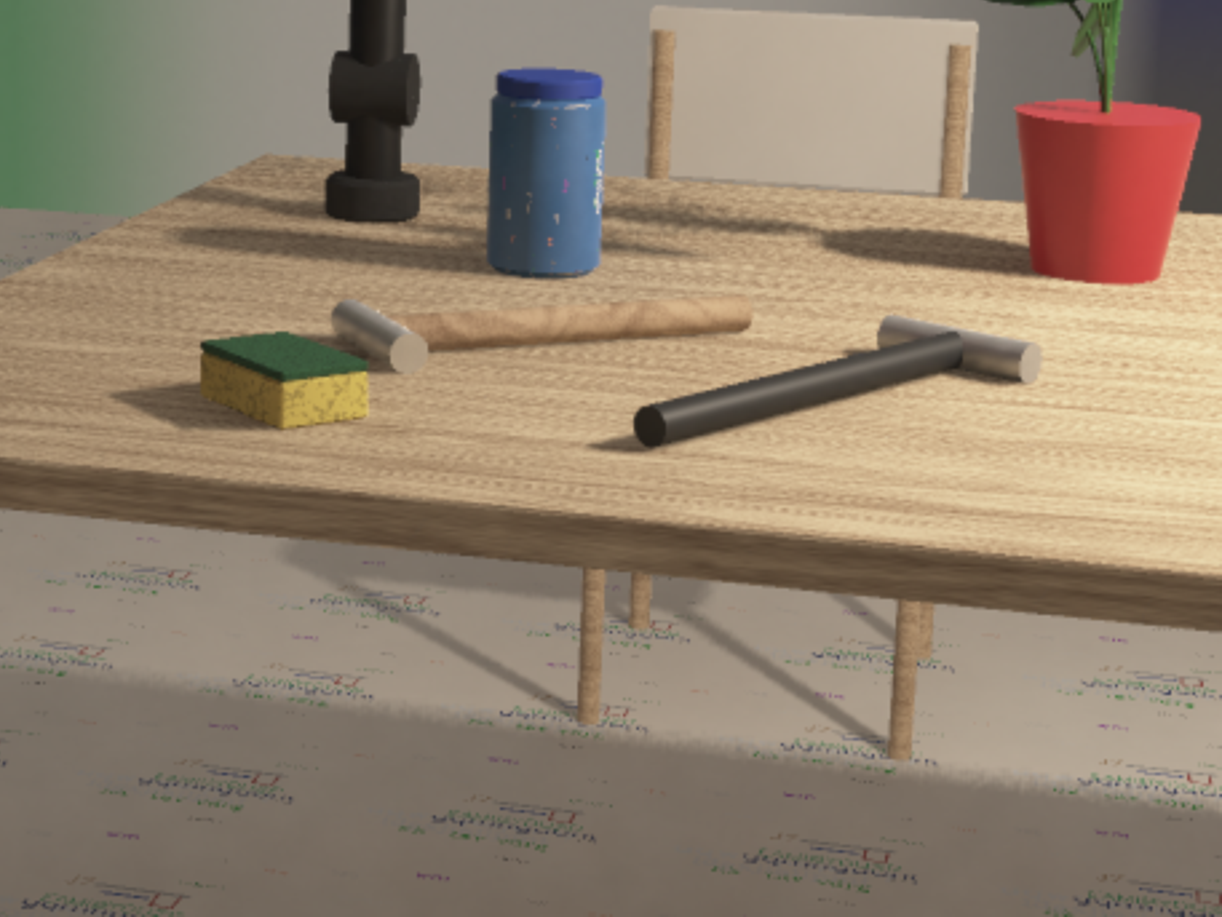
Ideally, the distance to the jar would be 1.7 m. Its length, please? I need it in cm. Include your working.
Depth ≈ 202.0 cm
Endpoints: (543, 277), (549, 71)
Apparent size = √((549 − 543)² + (277 − 71)²) = 206 px
Focal length ≈ 2690 px
Real size = depth × apparent size / focal length = 202.0 × 206 / 2690 = 15.5 cm
